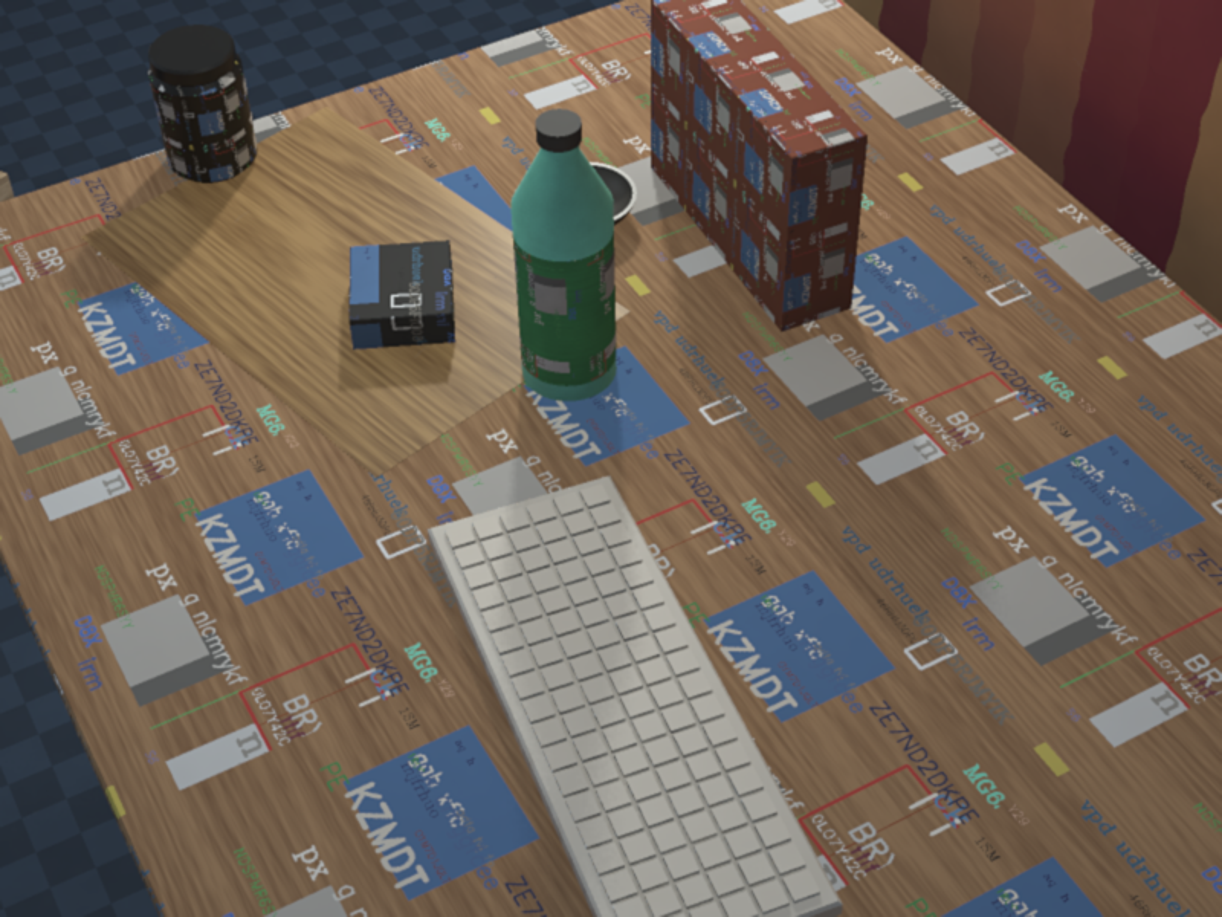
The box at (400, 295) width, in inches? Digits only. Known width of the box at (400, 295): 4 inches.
4
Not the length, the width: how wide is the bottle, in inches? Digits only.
3.5
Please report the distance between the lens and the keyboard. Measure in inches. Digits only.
62.7
